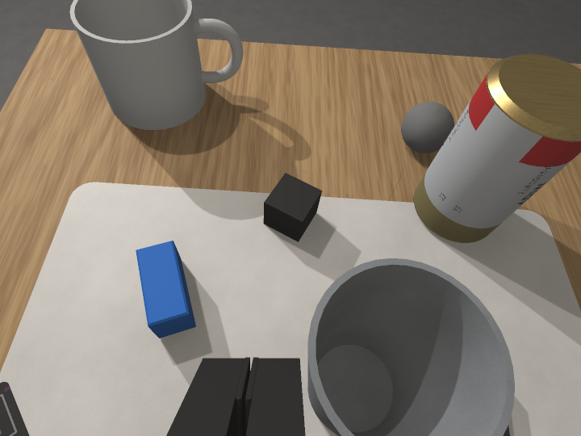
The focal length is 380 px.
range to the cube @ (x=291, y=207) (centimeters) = 25.9
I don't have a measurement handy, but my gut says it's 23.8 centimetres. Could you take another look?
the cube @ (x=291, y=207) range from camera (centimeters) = 25.9
